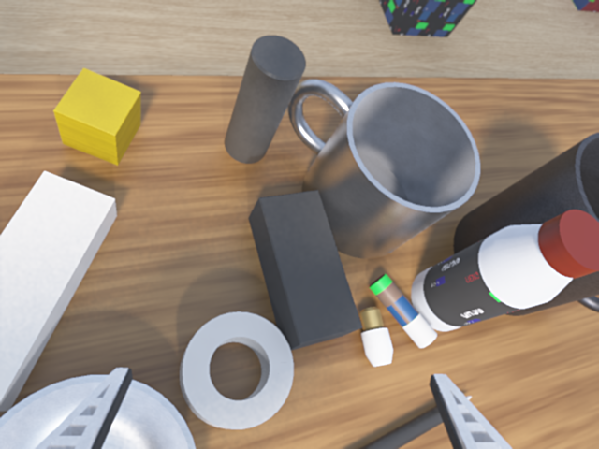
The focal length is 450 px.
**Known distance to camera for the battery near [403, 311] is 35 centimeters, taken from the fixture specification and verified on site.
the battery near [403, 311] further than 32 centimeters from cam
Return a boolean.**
True

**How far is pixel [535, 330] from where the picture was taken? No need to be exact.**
40 centimeters

